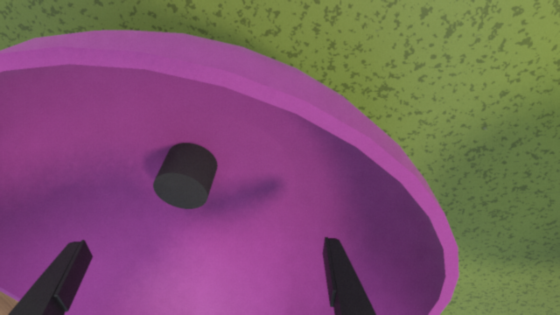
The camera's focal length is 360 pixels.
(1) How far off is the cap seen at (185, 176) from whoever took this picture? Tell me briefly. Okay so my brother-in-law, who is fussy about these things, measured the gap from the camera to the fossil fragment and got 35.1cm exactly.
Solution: Around 11.8cm.
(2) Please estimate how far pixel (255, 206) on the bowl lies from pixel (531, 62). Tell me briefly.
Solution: Just about 10.5cm.
